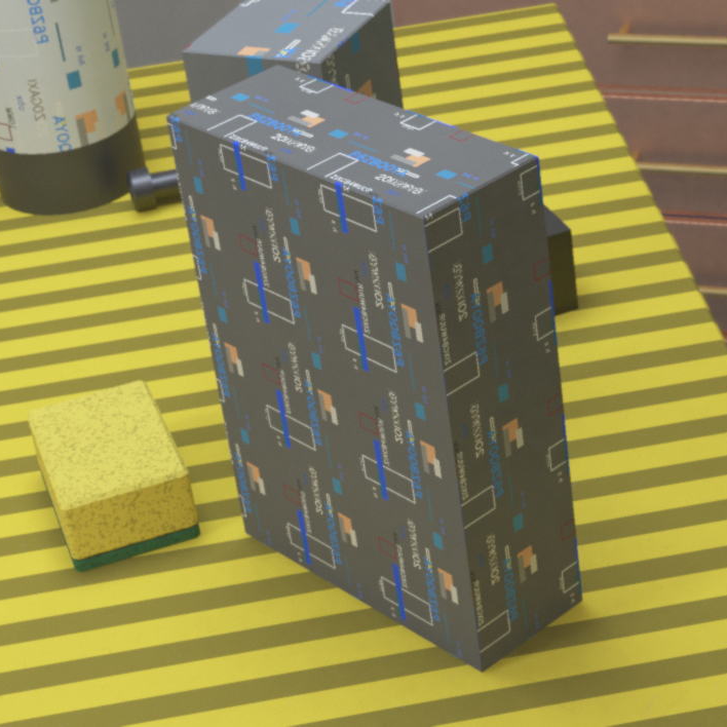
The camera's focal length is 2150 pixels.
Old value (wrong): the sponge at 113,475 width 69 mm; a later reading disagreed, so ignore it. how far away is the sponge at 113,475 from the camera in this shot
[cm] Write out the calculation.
Actual size ≈ 5.9 cm
Edge pixels: (49, 493), (180, 454)
Apparent size = √((180 − 49)² + (493 − 454)²) = 137 px
Depth = focal length × actual size / apparent size = 2150 × 5.9 / 137 = 92.6 cm
